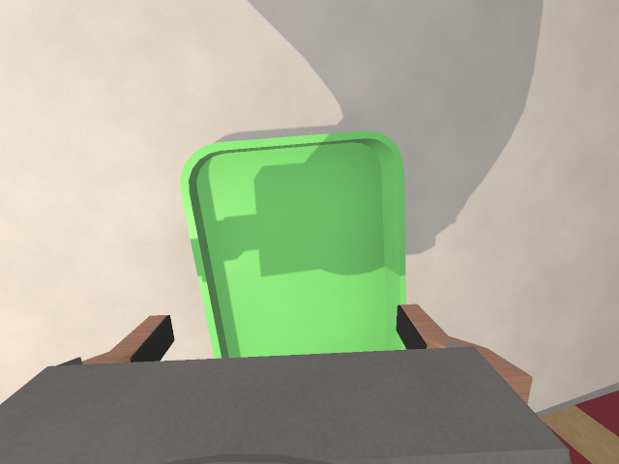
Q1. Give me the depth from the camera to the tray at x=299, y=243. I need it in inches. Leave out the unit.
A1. 7.4

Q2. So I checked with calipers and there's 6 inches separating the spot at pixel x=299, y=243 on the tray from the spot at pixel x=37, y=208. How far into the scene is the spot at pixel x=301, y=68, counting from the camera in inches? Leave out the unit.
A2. 6.6

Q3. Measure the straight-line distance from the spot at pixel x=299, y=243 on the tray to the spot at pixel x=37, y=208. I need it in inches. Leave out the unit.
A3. 6

